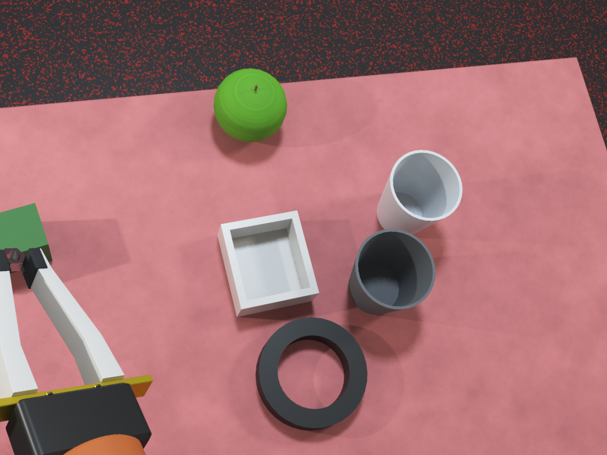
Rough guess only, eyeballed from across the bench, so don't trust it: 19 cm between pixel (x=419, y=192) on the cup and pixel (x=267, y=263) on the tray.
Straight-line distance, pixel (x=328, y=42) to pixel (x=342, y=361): 110 cm.
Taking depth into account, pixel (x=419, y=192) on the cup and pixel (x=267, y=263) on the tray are 20 cm apart.
